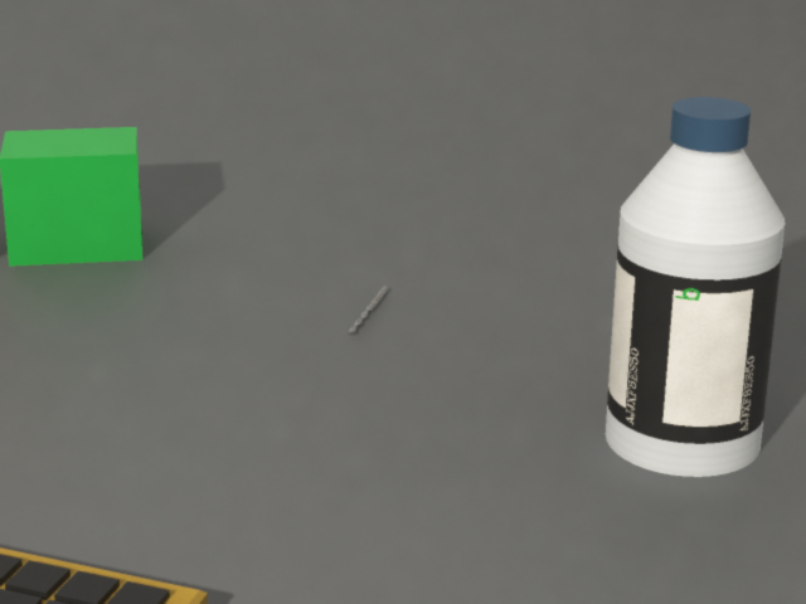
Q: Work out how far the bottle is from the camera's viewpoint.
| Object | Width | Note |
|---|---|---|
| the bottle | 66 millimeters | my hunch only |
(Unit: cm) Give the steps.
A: True size ≈ 6.3 cm
Opposite edges: (616, 280), (777, 292)
Size in the image = √((777 - 616)² + (292 - 280)²) = 161 px
Focal length ≈ 1680 px
Distance from the camera = focal length × true size / size in the image = 1680 × 6.3 / 161 = 65.7 cm
